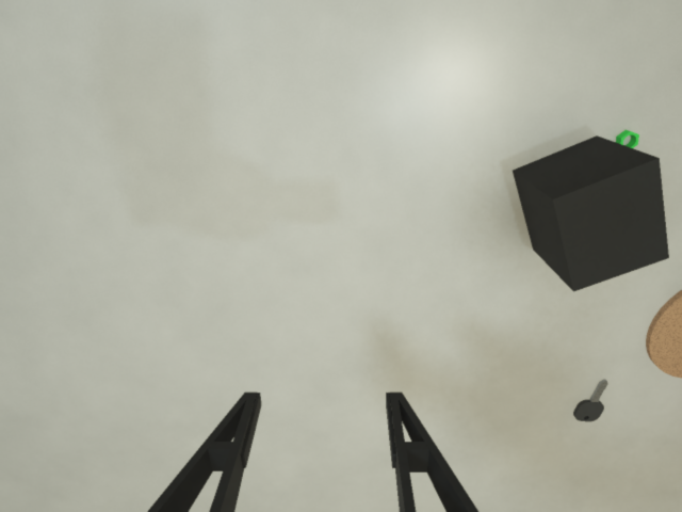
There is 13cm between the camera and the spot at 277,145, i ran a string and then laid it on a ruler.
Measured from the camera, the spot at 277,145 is 13cm away.
